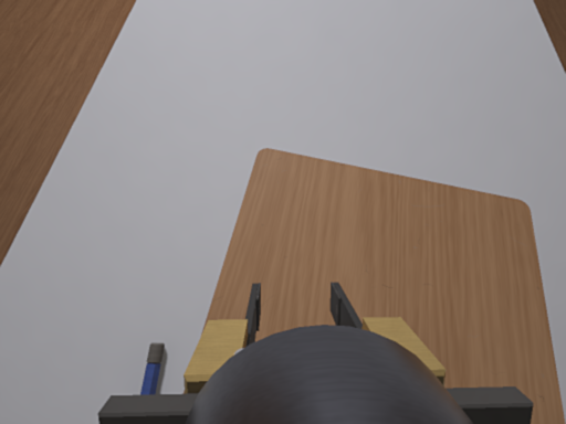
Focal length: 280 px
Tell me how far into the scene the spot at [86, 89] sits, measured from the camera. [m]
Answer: 1.239 metres
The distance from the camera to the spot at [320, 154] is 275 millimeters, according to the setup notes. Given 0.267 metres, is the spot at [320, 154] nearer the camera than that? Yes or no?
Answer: no
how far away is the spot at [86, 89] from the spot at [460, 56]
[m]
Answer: 1.535 metres
